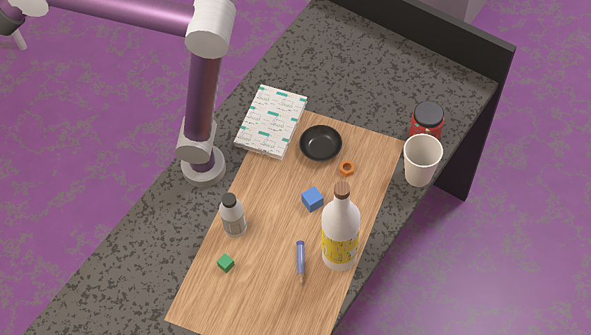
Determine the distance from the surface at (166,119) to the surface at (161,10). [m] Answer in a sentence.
A straight line from the surface at (166,119) to the surface at (161,10) would be 1.29 meters long.
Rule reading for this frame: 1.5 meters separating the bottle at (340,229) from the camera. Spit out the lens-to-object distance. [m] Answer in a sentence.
Seen from the camera, the bottle at (340,229) lies at a depth of 1.5 meters.
